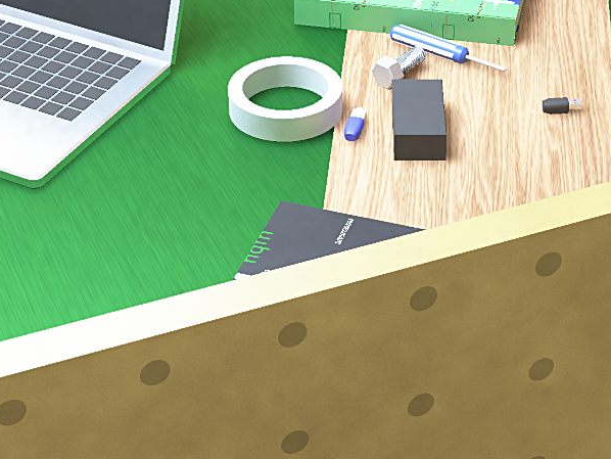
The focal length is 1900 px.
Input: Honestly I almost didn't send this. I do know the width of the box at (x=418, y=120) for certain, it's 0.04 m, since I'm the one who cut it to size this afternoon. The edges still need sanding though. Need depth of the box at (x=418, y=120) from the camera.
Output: 1.46 m
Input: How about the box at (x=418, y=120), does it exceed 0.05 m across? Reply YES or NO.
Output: NO
